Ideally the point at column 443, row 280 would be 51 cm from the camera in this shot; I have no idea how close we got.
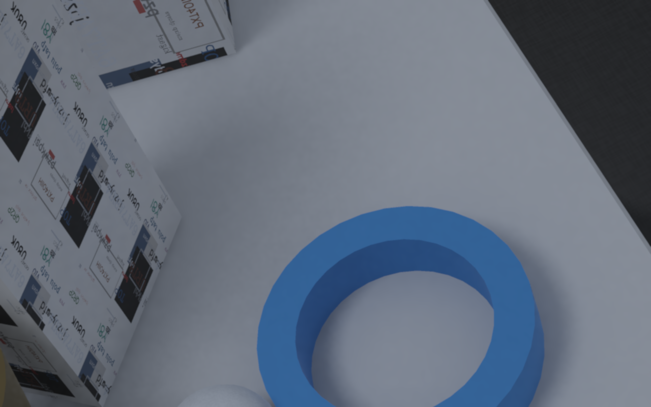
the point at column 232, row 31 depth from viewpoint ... 78.3 cm.
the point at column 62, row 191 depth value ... 64.1 cm.
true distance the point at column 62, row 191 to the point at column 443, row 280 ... 15.4 cm.
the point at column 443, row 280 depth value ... 68.6 cm.
